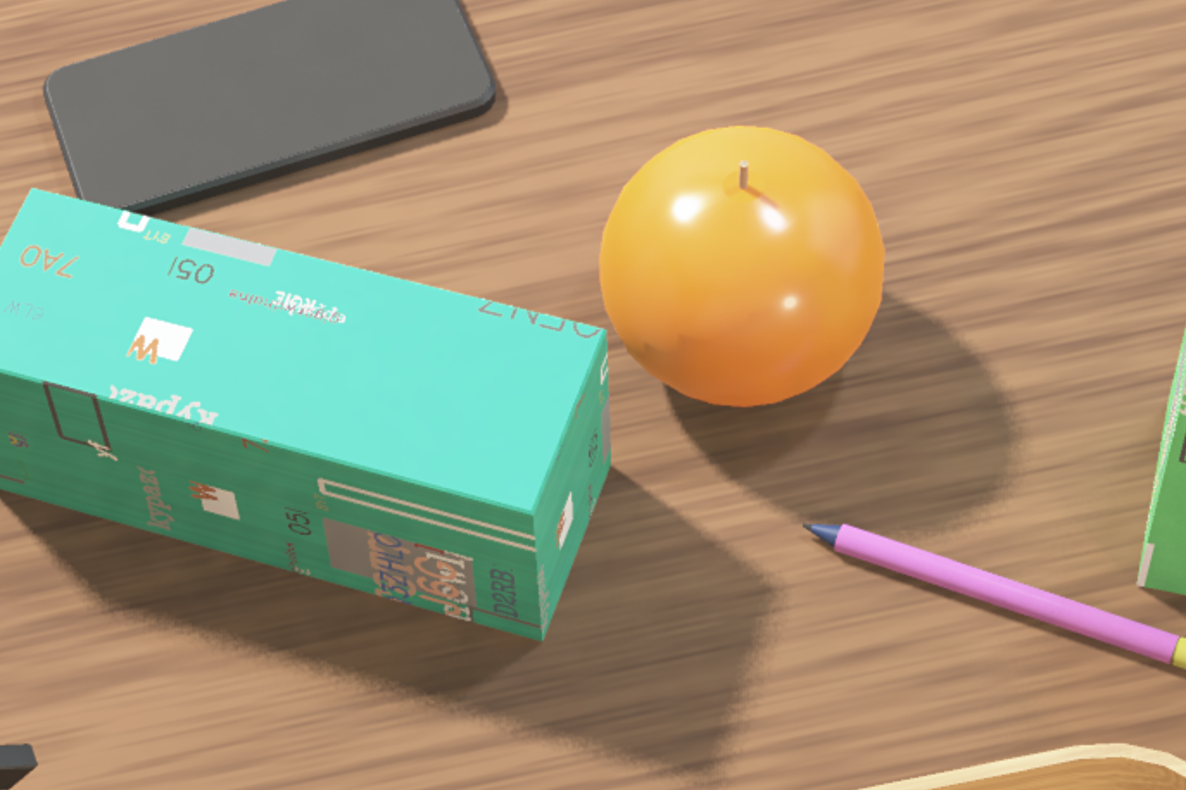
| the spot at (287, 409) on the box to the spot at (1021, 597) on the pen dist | 21.5 cm |
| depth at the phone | 98.3 cm |
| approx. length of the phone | 14.1 cm |
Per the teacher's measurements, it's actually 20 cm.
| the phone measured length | 20 cm |
